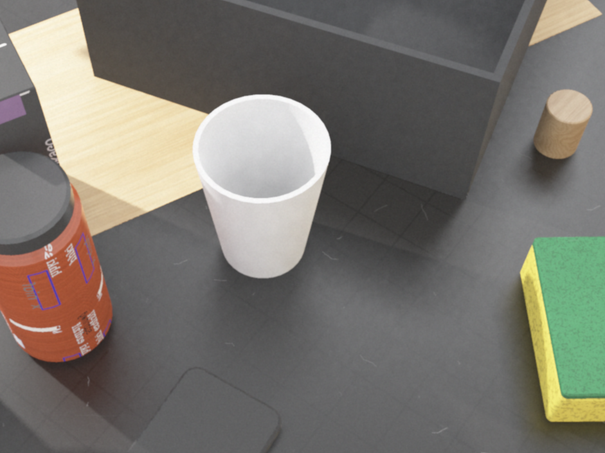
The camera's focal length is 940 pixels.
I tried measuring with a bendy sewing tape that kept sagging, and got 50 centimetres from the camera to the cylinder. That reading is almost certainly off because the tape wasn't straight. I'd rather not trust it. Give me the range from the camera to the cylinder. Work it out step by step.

Actual size ≈ 4.9 cm
Endpoints: (548, 156), (575, 91)
Size in the image = √((575 − 548)² + (156 − 91)²) = 70 px
Depth = focal length × actual size ÷ size in the image = 940 × 4.9 ÷ 70 = 65.8 cm
